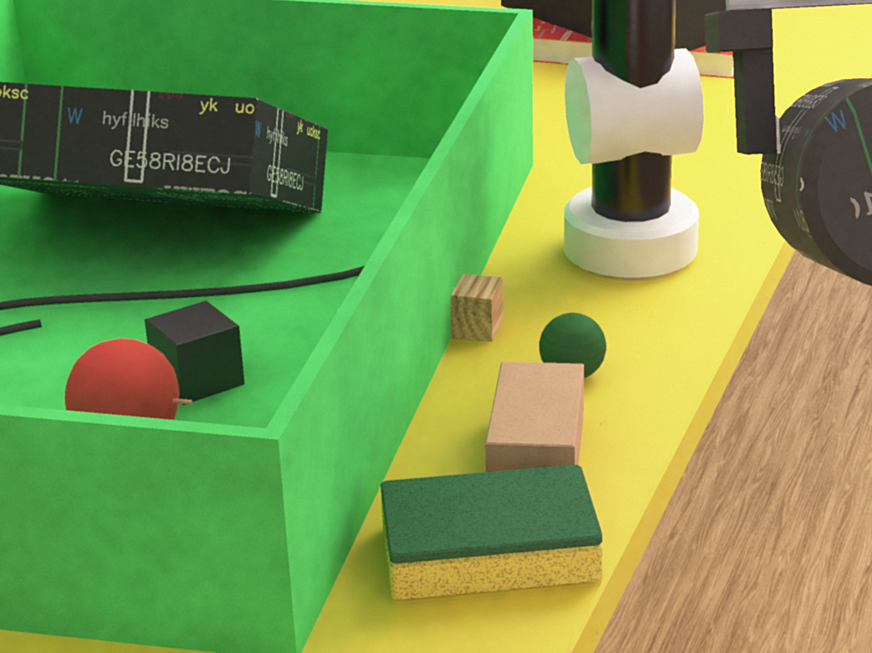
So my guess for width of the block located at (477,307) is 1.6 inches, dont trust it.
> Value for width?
1.2 inches.
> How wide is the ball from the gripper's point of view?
1.5 inches.
